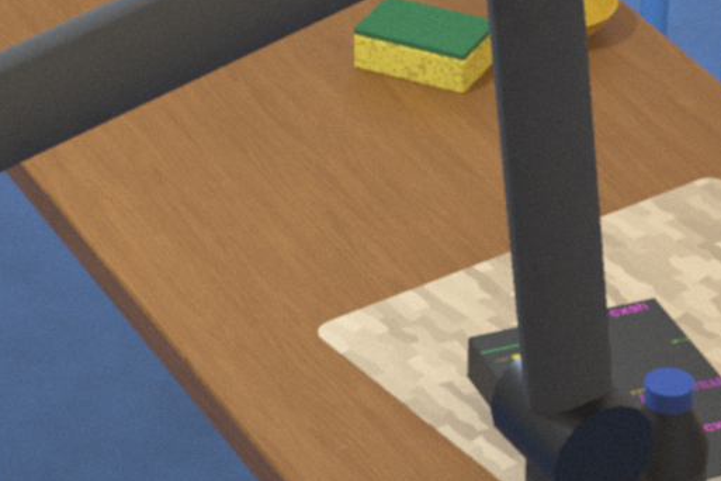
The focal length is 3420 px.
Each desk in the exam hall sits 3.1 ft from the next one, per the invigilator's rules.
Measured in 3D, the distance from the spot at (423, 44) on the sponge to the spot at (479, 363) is 1.4 ft.
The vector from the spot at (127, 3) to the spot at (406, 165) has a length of 3.1 ft.
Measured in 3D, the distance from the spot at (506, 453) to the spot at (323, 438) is 0.4 ft.
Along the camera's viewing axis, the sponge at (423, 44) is 8.5 ft out.
